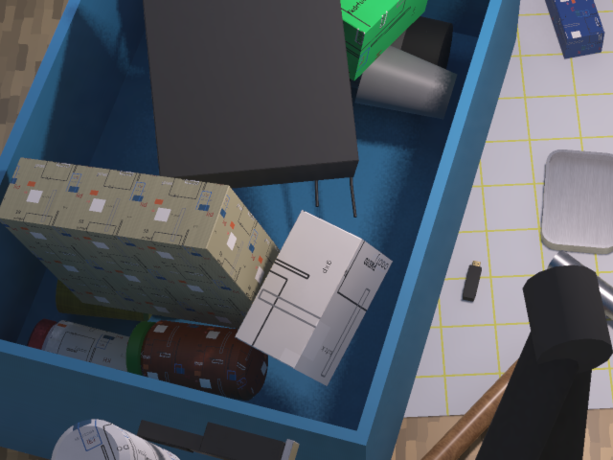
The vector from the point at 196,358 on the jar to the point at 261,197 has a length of 0.29 meters.
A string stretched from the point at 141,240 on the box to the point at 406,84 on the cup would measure 0.39 meters.
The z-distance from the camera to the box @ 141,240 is 1.75 meters.
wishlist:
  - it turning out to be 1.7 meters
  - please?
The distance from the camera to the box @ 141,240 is 1.75 meters.
